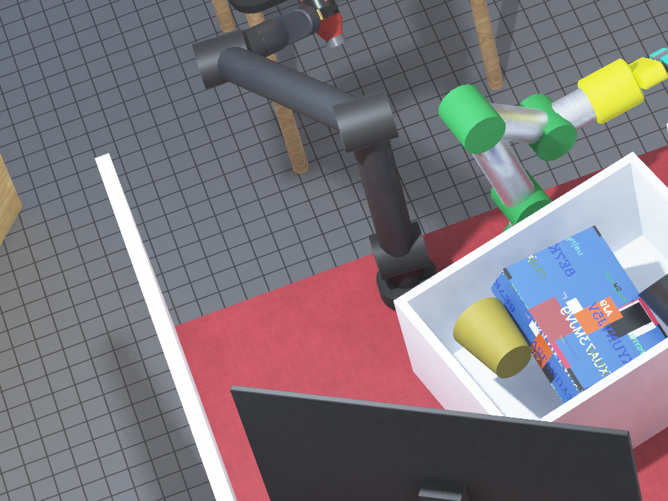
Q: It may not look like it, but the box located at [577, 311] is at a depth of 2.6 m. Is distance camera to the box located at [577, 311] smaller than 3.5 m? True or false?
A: true
